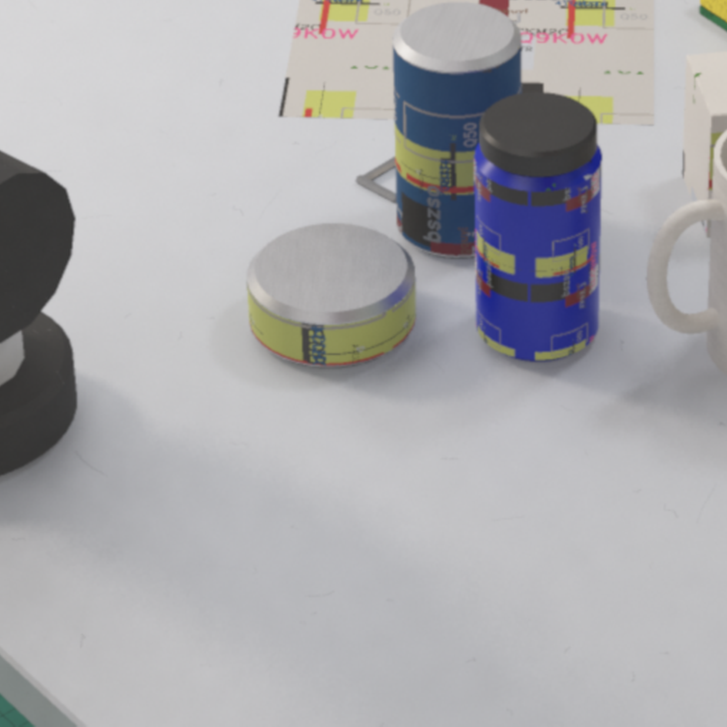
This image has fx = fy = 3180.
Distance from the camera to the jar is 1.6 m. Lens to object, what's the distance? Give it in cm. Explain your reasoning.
Depth ~ 160.0 cm, as given
No estimate is needed, so the answer is 160.0 cm.
